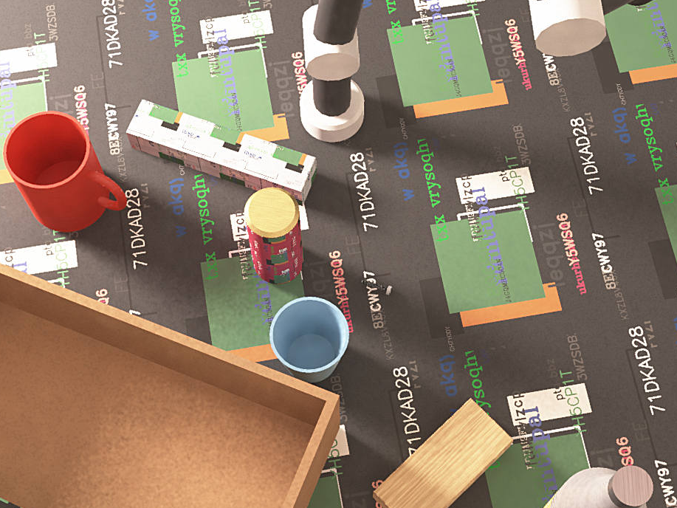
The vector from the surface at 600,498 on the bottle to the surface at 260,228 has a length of 0.41 m.
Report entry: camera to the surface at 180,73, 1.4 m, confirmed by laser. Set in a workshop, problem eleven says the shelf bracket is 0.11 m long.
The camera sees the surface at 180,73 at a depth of 1.4 m.
